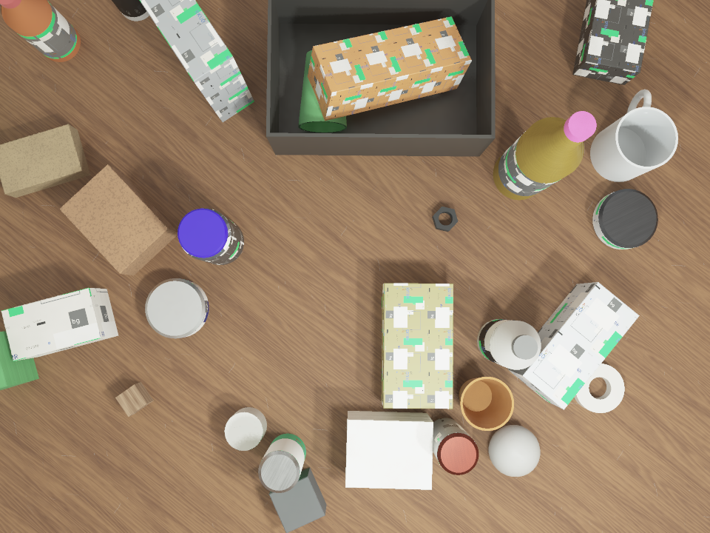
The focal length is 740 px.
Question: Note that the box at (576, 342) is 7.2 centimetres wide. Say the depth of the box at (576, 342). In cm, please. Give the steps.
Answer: Actual size = 7.2 cm (your figure)
Edge pixels: (546, 321), (600, 364)
Apparent size = √((600 − 546)² + (364 − 321)²) = 69 px
Distance from the camera = focal length × actual size ÷ apparent size = 740 × 7.2 ÷ 69 = 77.2 cm
